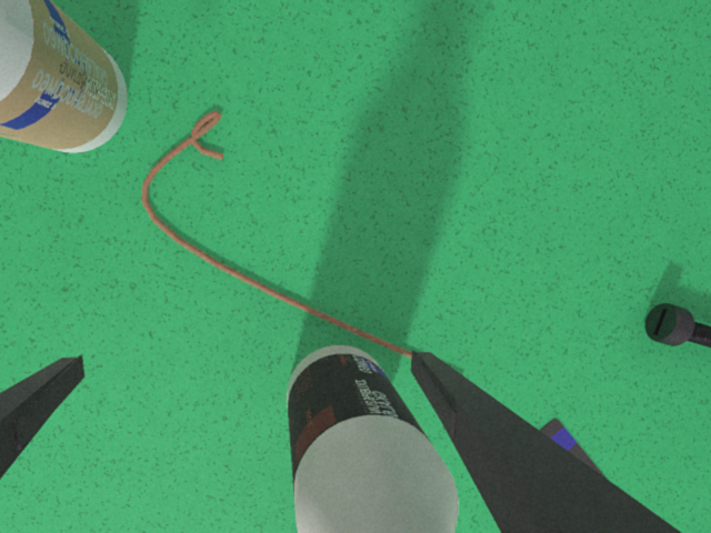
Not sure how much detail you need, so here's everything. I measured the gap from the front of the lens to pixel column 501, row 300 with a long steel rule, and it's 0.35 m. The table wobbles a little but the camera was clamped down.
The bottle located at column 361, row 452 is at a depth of 0.2 m.
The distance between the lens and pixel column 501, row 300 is 0.35 m.
